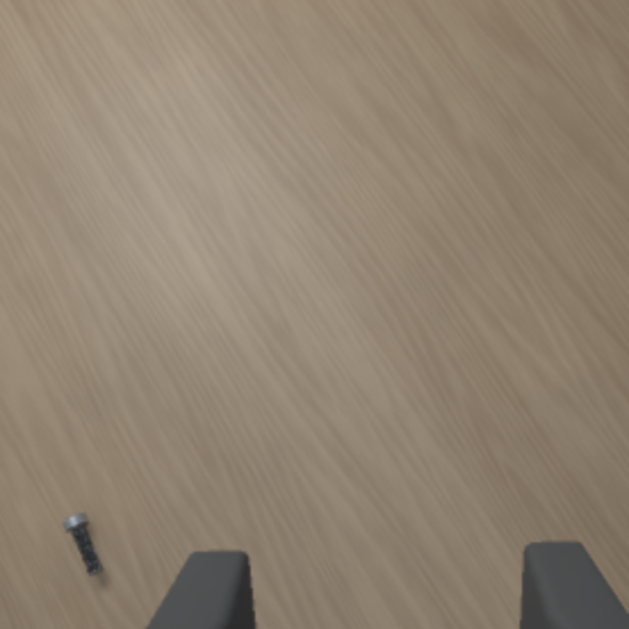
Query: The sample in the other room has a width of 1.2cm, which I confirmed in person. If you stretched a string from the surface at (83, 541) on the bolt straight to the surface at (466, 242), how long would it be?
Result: That's roughly 19.6cm.
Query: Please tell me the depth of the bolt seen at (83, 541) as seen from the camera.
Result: Roughly 31cm from the viewpoint.
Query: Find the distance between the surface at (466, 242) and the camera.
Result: Estimated at 33.9cm.
